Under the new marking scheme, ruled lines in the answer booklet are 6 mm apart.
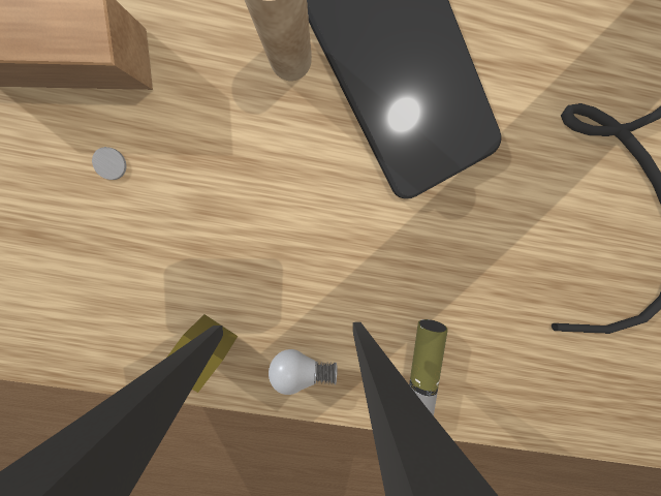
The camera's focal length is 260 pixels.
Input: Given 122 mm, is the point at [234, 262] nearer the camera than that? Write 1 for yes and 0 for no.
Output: 0
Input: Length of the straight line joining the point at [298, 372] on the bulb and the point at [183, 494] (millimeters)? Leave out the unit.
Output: 1687
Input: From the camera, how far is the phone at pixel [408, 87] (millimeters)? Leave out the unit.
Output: 142
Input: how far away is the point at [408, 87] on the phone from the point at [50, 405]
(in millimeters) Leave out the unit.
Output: 1784
